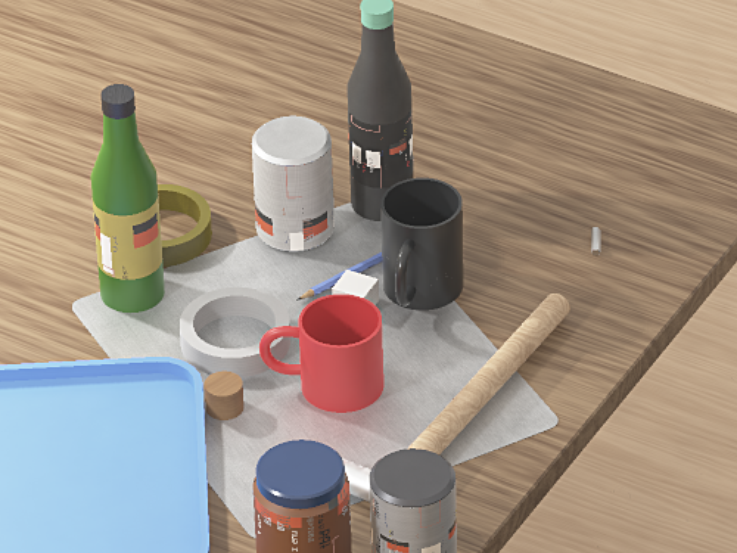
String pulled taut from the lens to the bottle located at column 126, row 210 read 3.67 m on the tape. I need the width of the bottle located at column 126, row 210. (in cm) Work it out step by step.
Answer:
Distance = 367.0 cm, as given
Edges: (94, 200), (157, 196)
Size in the image = √((157 - 94)² + (200 - 196)²) = 63 px
Focal length ≈ 4590 px
Real size = distance × size in the image / focal length = 367.0 × 63 / 4590 = 5.0 cm
